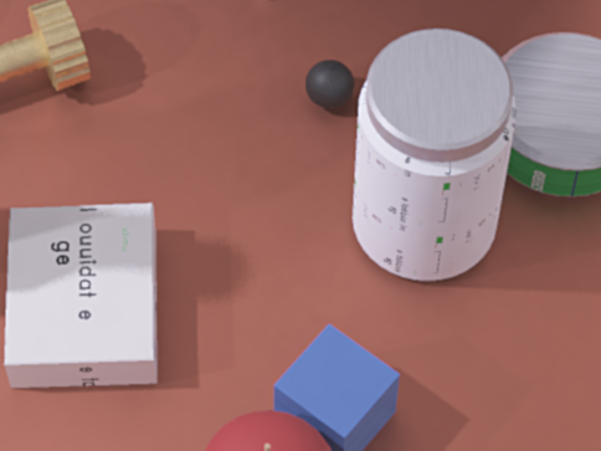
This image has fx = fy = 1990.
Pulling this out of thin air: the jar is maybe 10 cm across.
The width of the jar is 7 cm.
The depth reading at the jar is 91 cm.
